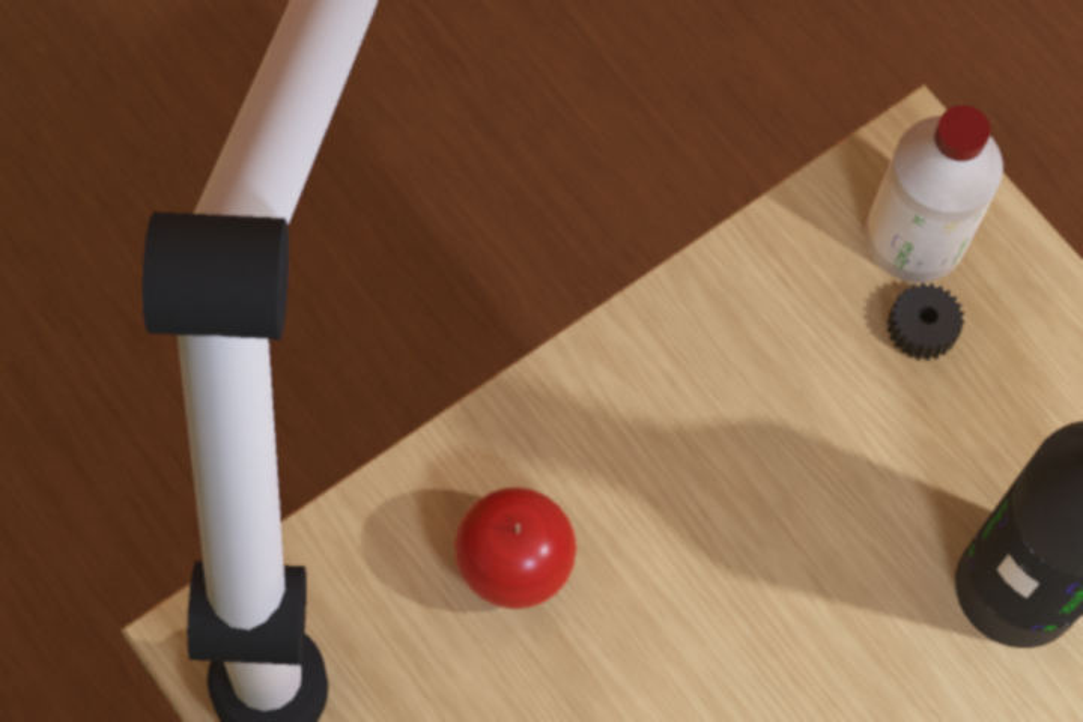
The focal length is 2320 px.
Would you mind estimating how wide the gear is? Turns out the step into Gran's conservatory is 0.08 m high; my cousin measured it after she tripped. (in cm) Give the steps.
Depth ≈ 142.6 cm
Edge pixels: (894, 302), (956, 340)
Apparent size = √((956 − 894)² + (340 − 302)²) = 73 px
Physical size = depth × apparent size / focal length = 142.6 × 73 / 2320 = 4.5 cm
